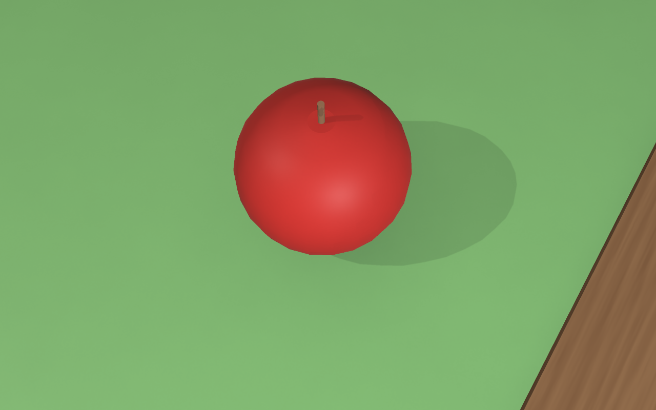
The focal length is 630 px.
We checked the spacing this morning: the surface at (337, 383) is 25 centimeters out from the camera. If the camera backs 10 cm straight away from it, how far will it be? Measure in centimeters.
It works out to 35 cm.
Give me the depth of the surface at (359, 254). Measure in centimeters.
It's 27.4 cm away.
